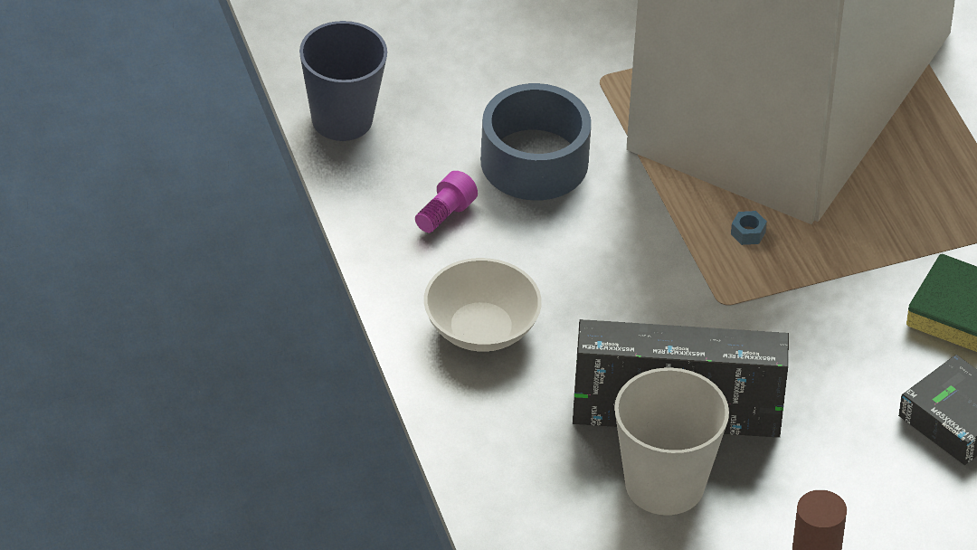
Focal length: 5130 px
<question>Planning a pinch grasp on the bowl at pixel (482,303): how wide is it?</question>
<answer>Roughly 9 cm.</answer>
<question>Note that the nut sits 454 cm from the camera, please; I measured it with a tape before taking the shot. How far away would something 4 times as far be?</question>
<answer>That comes to 1816 cm.</answer>
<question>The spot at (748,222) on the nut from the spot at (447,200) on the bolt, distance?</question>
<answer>I get 27 cm.</answer>
